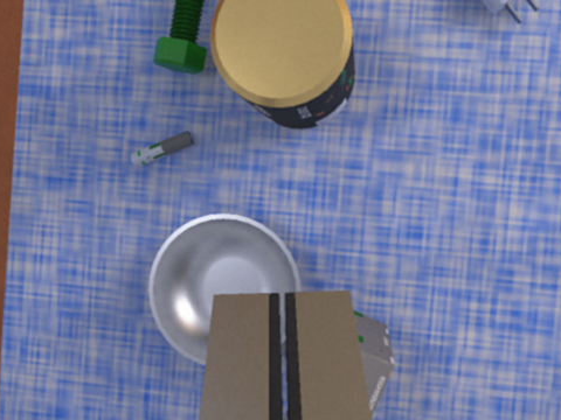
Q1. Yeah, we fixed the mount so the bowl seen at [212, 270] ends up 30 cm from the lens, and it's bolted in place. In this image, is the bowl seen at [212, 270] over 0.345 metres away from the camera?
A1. No

